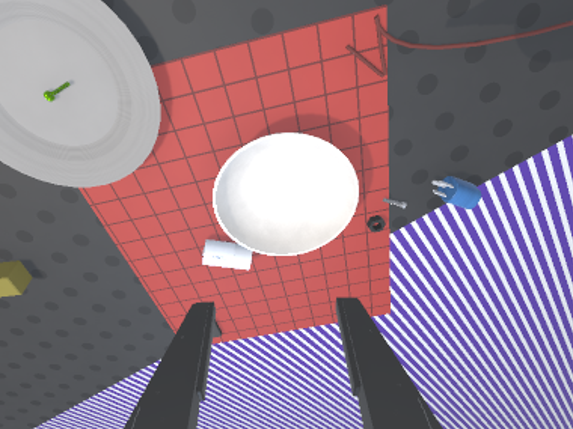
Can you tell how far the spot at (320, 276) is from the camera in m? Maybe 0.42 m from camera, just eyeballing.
Approx. 0.53 m.
